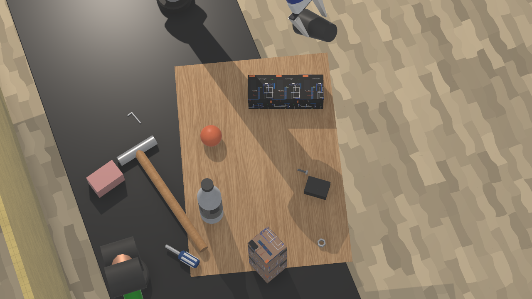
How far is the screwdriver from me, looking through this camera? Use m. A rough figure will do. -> 3.4 m
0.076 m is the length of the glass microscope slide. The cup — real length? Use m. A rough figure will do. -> 0.1 m
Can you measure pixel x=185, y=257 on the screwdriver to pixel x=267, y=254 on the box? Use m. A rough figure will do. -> 0.3 m
